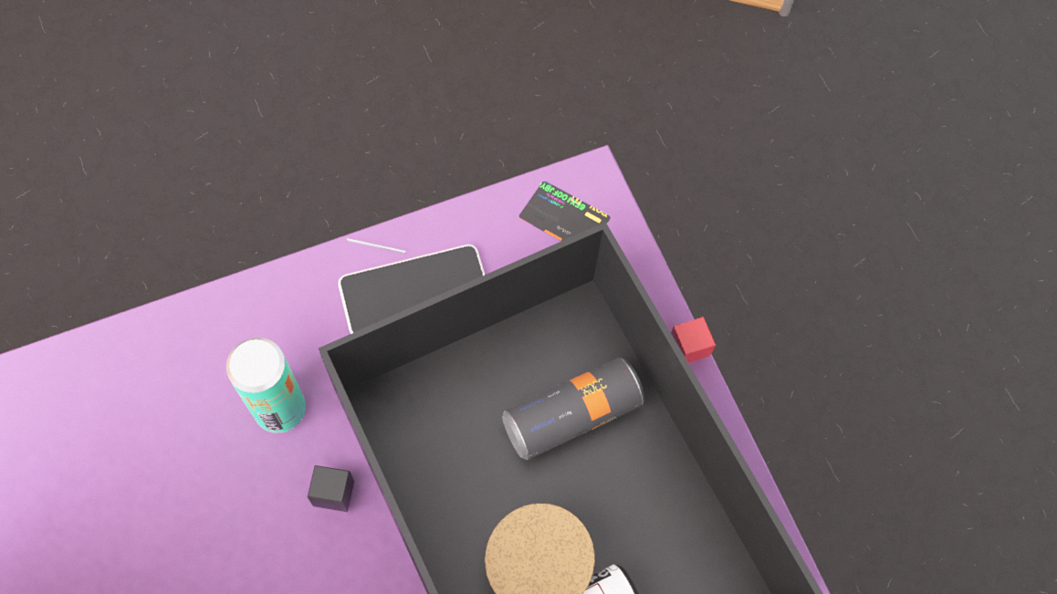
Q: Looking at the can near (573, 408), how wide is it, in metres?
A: 0.052 m, roughly.
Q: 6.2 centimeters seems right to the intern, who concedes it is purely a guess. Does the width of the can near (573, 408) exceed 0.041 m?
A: Yes
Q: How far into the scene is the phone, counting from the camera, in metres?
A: Somewhere near 1.202 m.
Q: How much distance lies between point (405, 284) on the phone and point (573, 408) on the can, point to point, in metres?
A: I get 0.233 m.
